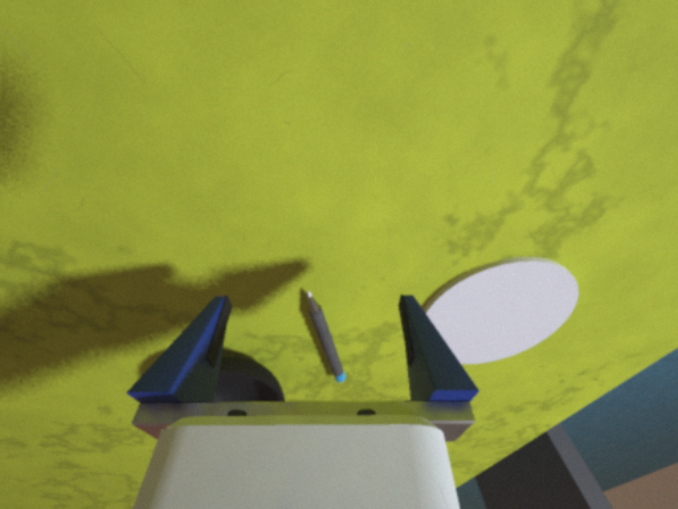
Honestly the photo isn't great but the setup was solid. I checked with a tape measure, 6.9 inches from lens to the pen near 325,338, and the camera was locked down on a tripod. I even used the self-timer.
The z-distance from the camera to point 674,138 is 4.8 inches.
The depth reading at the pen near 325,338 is 6.9 inches.
